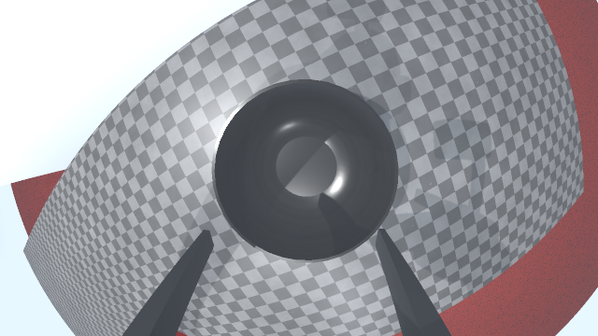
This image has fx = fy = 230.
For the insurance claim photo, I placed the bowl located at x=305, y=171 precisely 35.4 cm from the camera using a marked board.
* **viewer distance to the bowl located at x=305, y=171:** 35.4 cm
